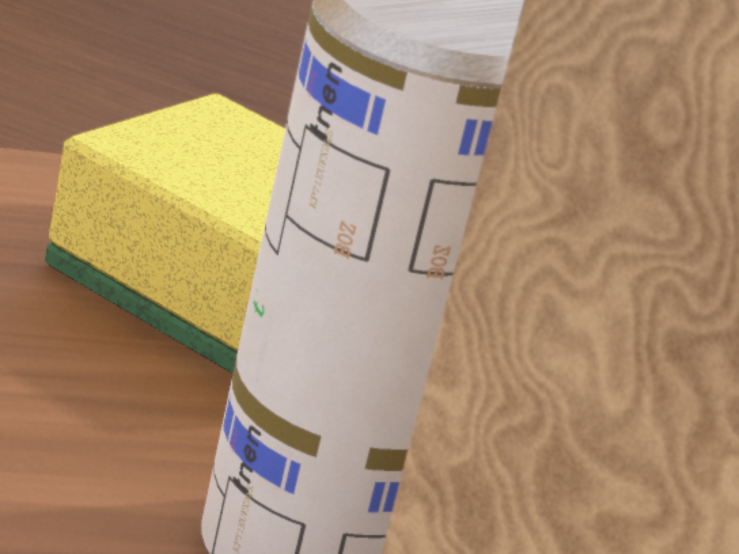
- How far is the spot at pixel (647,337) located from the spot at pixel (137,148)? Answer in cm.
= 31
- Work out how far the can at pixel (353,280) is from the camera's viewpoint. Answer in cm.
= 46.1
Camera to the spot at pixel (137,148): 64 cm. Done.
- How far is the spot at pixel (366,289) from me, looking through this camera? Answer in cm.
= 48.9
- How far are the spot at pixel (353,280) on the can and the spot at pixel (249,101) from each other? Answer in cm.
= 228.6
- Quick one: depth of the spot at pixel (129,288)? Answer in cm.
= 63.9
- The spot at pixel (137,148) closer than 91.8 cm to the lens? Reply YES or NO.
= YES
